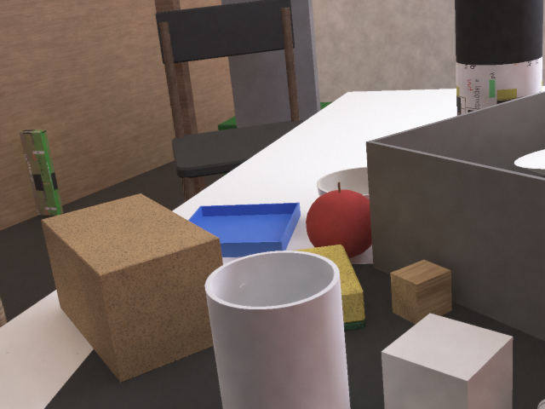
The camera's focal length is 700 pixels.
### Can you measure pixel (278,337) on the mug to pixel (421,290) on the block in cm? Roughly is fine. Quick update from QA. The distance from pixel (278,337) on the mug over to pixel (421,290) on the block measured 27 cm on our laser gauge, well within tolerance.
27 cm.

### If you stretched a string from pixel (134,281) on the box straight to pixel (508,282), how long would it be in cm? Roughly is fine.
38 cm.

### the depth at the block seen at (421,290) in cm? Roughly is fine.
74 cm.

